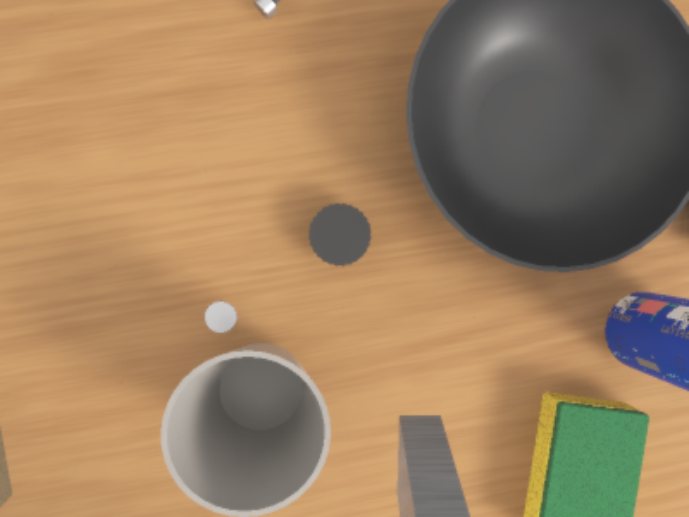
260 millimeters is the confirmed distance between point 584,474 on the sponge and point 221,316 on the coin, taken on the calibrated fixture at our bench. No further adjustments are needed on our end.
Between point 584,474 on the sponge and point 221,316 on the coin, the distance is 260 millimeters.
